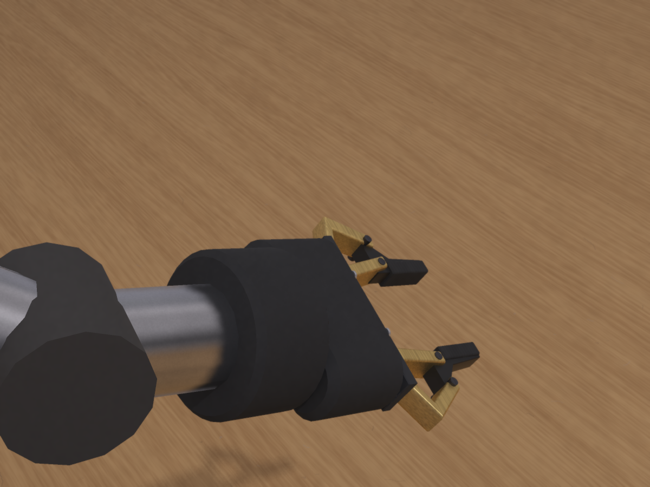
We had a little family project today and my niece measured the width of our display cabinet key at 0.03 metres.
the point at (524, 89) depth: 1.61 metres
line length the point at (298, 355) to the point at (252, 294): 0.03 metres
